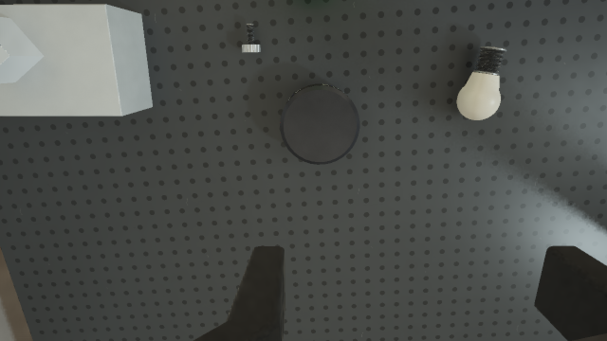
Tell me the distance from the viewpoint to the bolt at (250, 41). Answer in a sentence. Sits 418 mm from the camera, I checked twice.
That's 418 mm.
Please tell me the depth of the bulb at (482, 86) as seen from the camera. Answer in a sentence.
The camera is 404 mm from the bulb at (482, 86).
